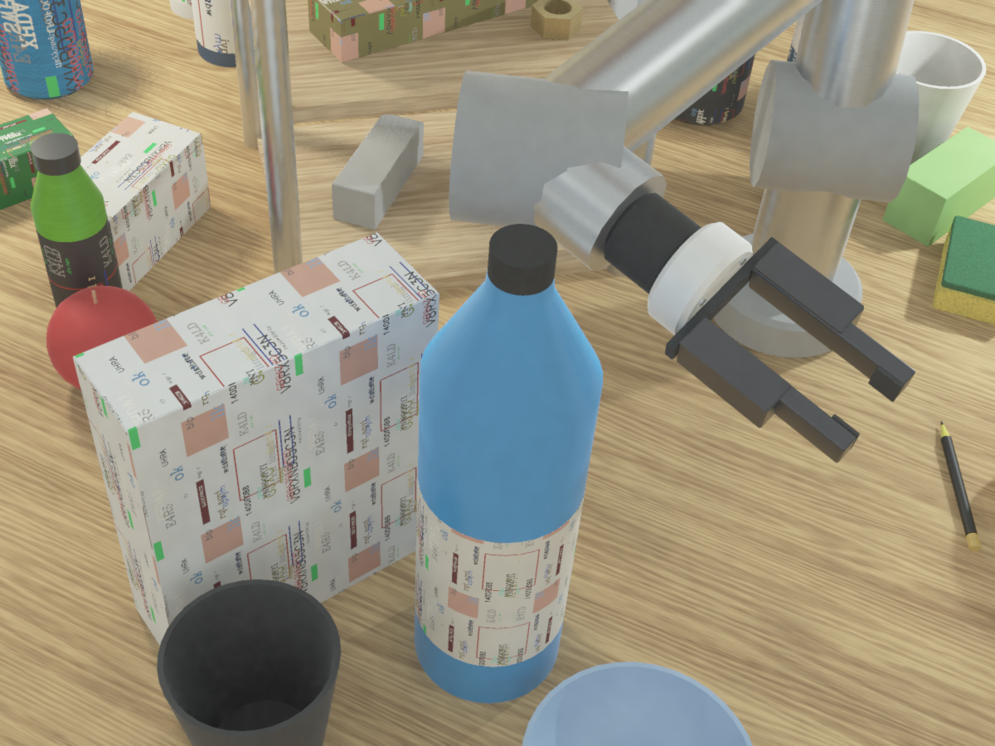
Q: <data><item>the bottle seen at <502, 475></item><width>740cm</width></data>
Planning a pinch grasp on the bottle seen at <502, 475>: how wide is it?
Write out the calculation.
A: 740cm can't be right, so I'll go by the picture.
Distance ≈ 63.5 cm
Opposite edges: (418, 461), (589, 465)
Apparent size = √((589 - 418)² + (465 - 461)²) = 171 px
Focal length ≈ 1290 px
Actual size = distance × apparent size / focal length = 63.5 × 171 / 1290 = 8.4 cm
